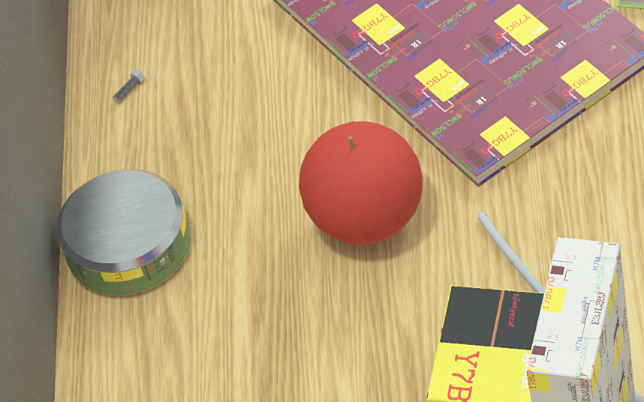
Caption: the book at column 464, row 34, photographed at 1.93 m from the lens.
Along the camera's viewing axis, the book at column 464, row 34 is 1.93 m out.
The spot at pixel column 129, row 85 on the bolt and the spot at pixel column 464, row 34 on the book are 0.26 m apart.
